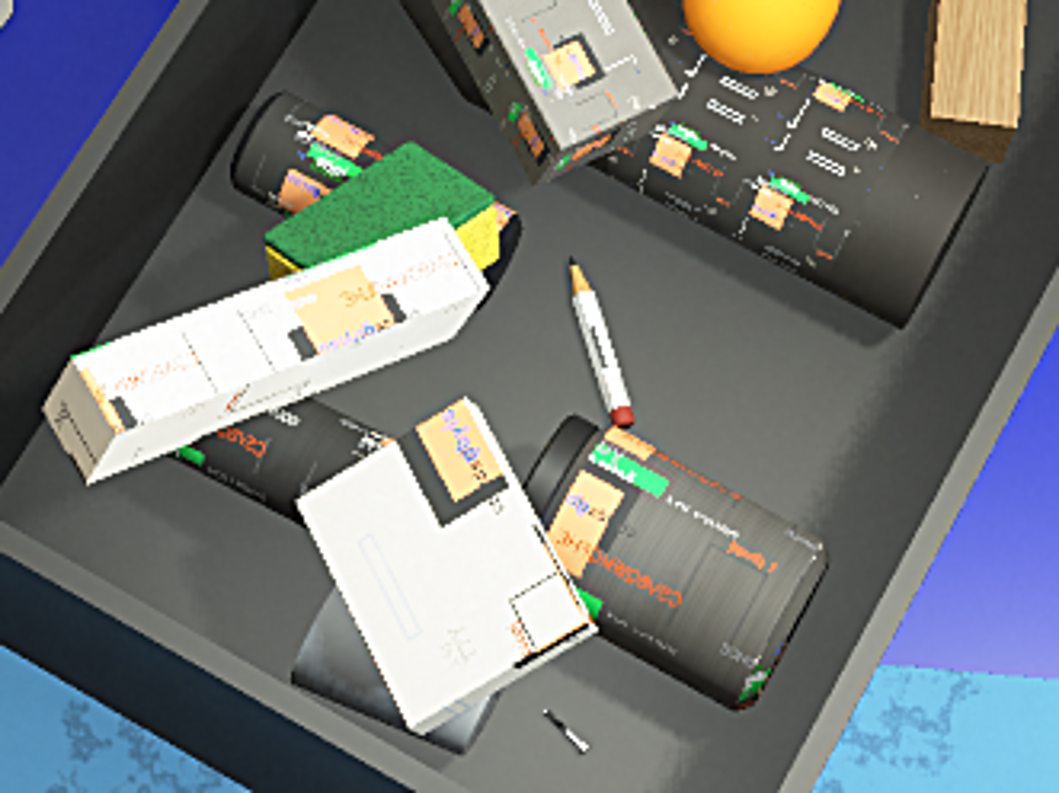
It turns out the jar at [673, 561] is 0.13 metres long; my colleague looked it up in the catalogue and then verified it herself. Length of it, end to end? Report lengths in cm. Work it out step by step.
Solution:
Real size = 13.0 cm (as stated)
Answer: 13.0 cm
